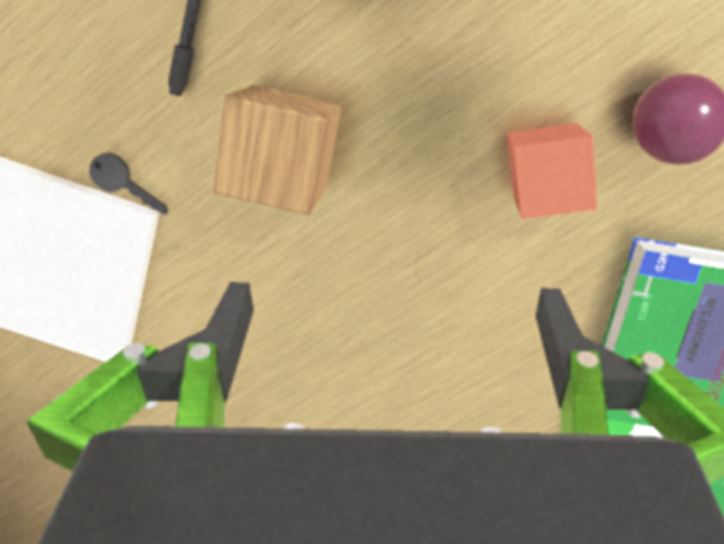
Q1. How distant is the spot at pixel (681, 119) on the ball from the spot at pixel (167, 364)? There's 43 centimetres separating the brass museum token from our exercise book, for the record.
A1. Around 23.4 centimetres

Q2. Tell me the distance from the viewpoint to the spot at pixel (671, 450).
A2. Around 9.6 centimetres

